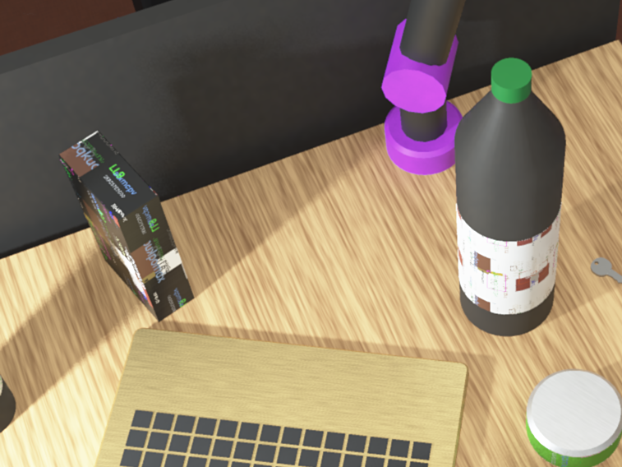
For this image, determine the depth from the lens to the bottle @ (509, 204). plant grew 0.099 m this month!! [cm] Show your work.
Real size ≈ 8.5 cm
Opposite edges: (456, 197), (561, 197)
Size in the image = 561 - 456 = 105 px
Focal length ≈ 1360 px
Depth = focal length * real size / size in the image = 1360 * 8.5 / 105 = 110.1 cm
